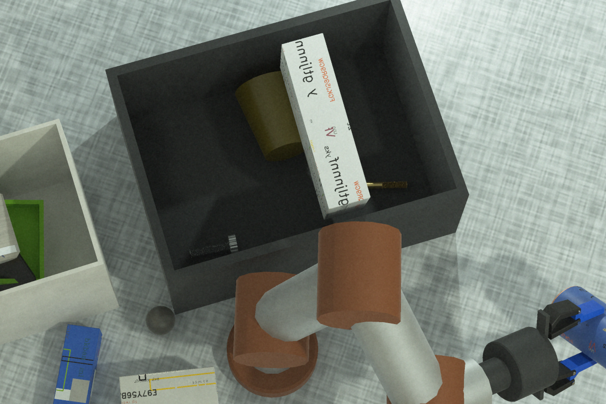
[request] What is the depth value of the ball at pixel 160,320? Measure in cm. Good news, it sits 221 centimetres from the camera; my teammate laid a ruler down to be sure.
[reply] I'll go with the given 221 centimetres.
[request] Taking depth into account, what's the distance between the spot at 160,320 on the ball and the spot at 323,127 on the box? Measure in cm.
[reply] I get 35 centimetres.
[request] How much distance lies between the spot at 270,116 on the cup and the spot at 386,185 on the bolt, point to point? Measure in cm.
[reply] 19 centimetres
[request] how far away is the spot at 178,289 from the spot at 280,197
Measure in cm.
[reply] 24 centimetres
